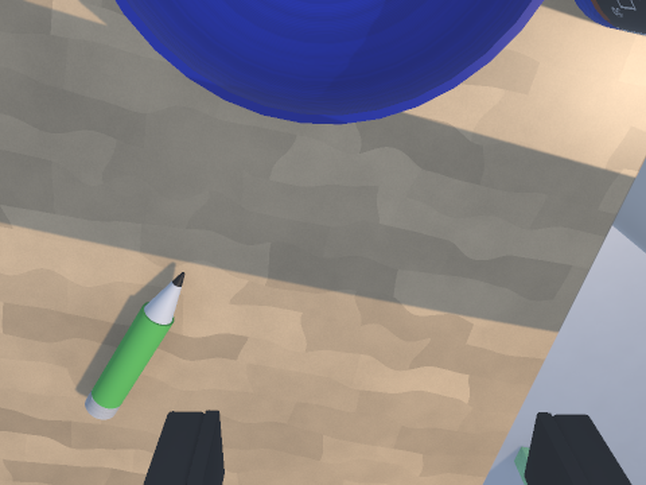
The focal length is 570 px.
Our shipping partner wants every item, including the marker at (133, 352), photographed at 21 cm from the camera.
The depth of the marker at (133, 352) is 27 cm.
